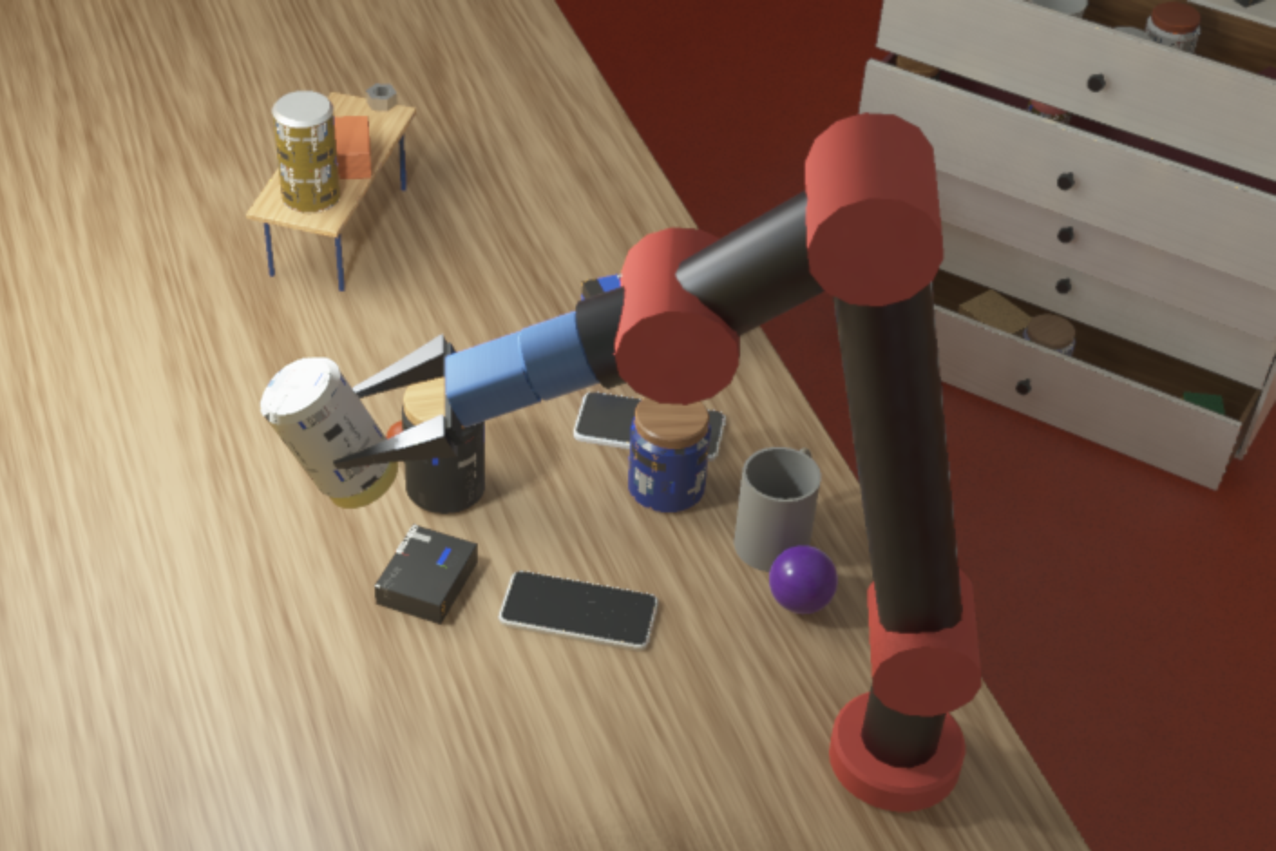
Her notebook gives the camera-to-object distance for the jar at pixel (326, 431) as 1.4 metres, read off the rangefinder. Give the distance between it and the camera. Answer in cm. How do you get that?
Depth = 140.0 cm (given)
No estimate is needed, so the answer is 140.0 cm.
